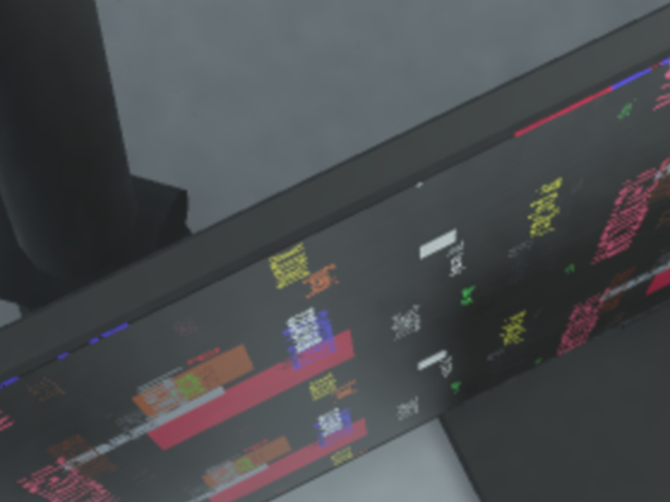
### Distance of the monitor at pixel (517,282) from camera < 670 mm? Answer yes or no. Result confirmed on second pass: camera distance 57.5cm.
Yes

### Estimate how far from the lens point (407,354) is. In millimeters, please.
In camera coordinates, point (407,354) has a depth of 600 mm.

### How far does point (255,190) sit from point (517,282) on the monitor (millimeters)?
A straight line from point (517,282) on the monitor to point (255,190) would be 334 mm long.

